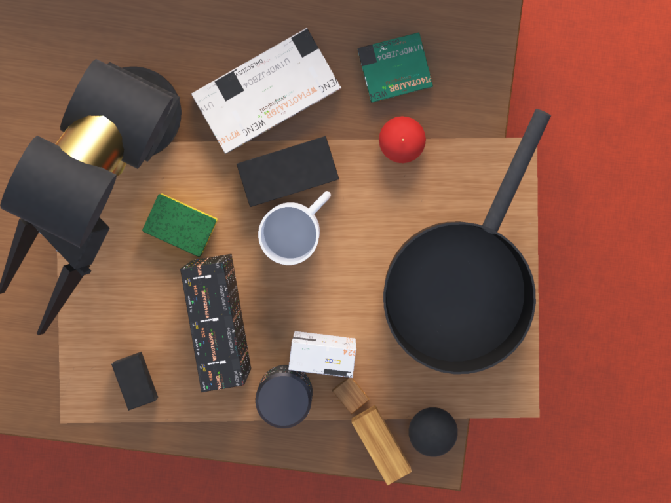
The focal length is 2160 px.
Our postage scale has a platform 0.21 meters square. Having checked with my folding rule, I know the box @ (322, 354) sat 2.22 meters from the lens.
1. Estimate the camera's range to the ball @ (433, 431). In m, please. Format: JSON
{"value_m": 2.3}
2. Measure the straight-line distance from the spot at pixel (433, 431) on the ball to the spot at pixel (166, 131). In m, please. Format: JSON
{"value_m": 0.43}
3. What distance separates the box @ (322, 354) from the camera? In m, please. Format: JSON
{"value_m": 2.22}
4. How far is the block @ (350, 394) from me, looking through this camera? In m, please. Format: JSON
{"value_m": 2.34}
